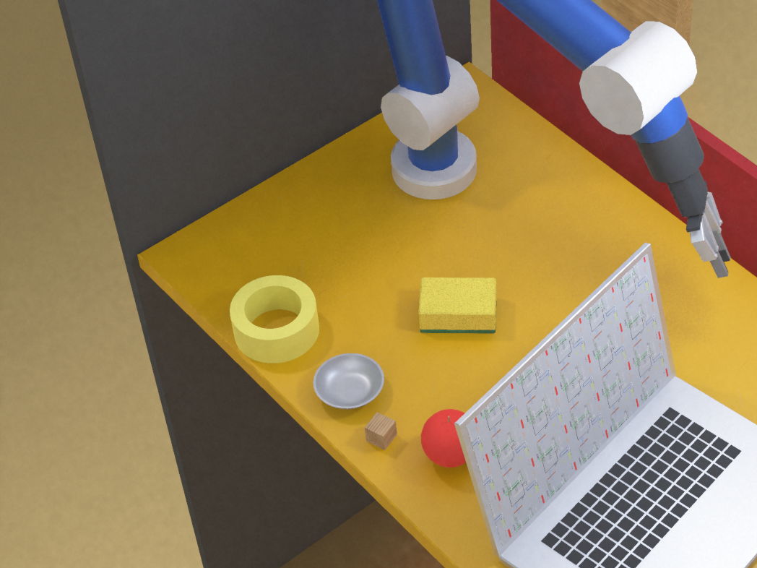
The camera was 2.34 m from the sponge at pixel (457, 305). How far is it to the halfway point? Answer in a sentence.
That comes to 1.17 m.

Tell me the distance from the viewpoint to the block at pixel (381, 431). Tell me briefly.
2.22 m.

